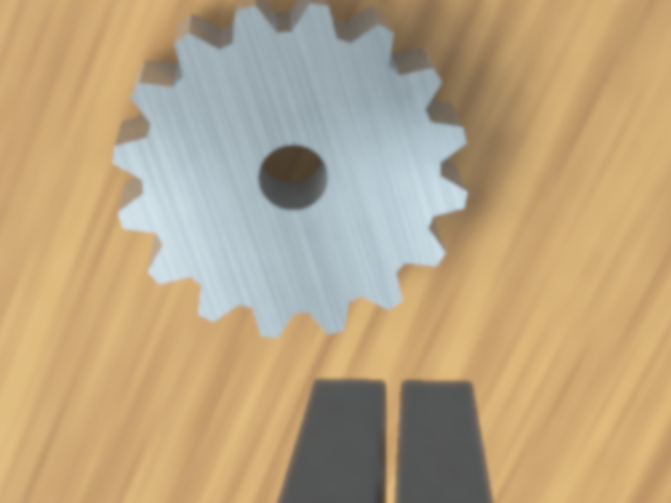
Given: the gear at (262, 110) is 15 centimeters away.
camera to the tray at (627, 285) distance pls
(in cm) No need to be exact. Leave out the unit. 17
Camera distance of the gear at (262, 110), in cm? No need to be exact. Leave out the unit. 15
